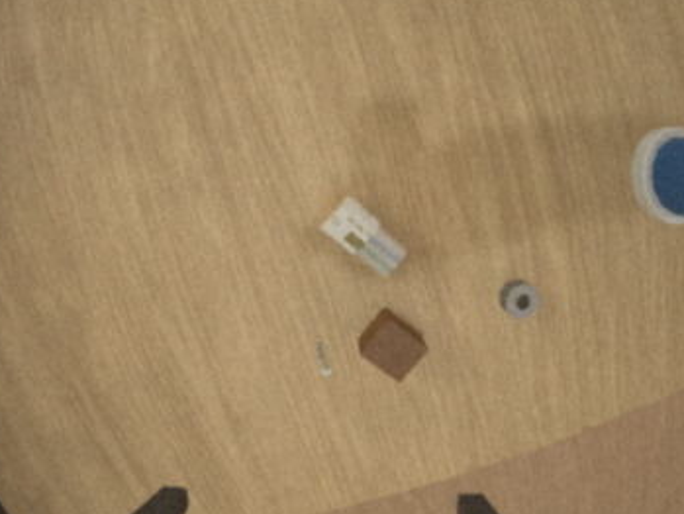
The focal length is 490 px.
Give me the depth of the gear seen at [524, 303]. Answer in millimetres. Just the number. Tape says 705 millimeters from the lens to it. 705
